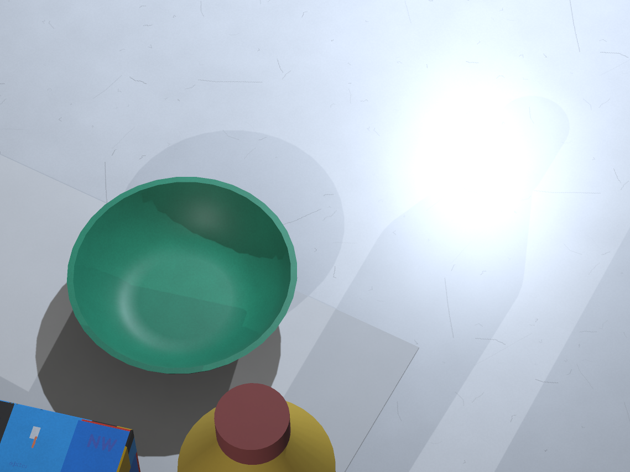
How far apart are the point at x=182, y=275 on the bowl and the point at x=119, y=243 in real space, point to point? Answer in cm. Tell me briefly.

That's roughly 3.4 centimeters.

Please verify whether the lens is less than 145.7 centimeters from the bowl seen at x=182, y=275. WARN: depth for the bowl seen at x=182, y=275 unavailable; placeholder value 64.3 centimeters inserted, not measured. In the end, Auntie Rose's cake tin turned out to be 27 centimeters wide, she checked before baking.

yes

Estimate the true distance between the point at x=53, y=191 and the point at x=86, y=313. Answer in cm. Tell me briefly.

It comes to 8.8 centimeters.

